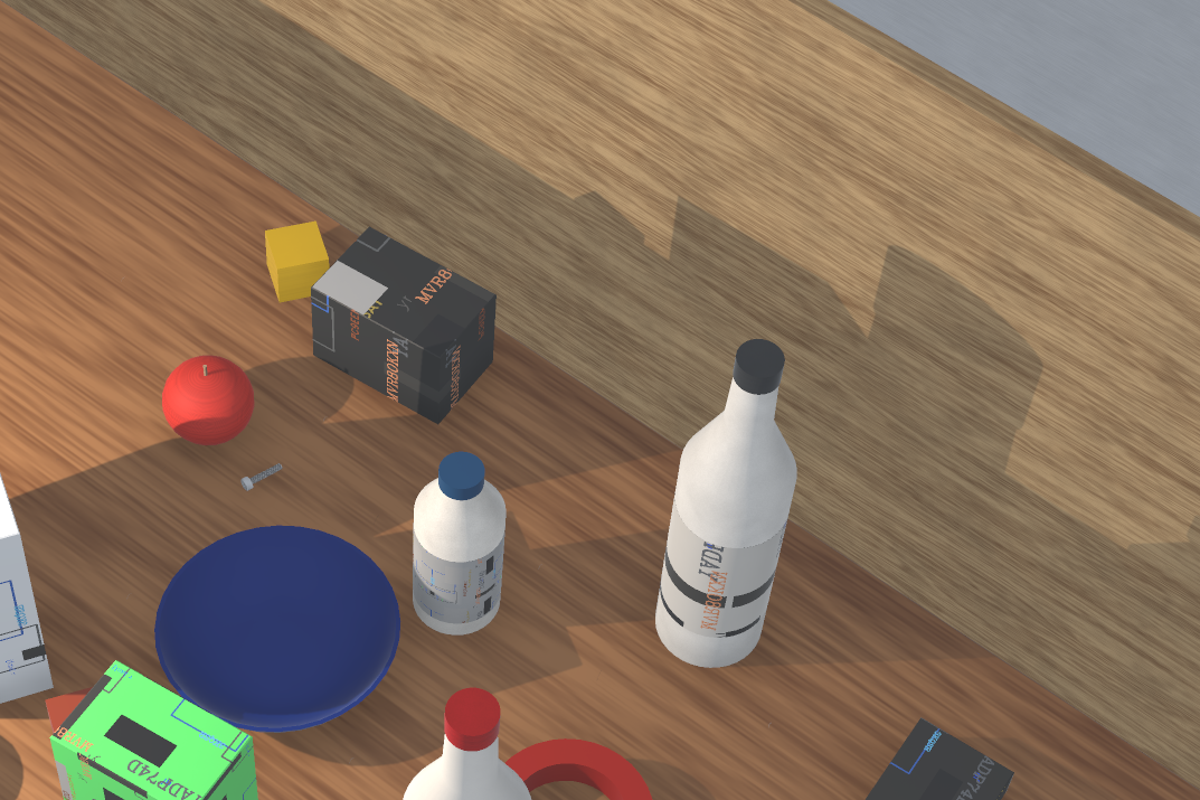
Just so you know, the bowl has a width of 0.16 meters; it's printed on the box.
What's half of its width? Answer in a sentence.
That would be 0.08 meters.
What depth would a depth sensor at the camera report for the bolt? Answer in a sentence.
The depth is 1.72 meters.
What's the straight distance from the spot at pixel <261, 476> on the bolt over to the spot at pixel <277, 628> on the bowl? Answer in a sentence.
It comes to 0.13 meters.
